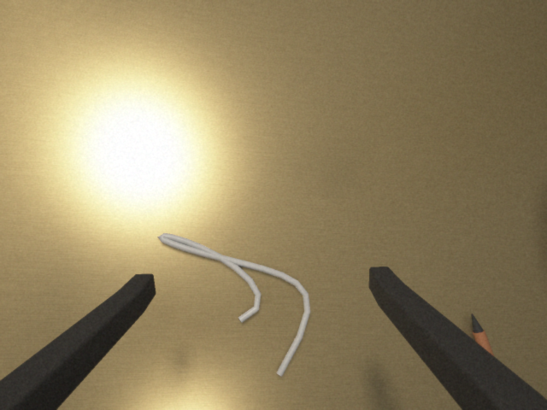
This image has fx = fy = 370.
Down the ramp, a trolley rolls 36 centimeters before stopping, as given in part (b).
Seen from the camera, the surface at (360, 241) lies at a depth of 30 centimeters.
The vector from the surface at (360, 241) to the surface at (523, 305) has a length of 16 centimeters.
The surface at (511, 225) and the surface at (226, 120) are 27 centimeters apart.
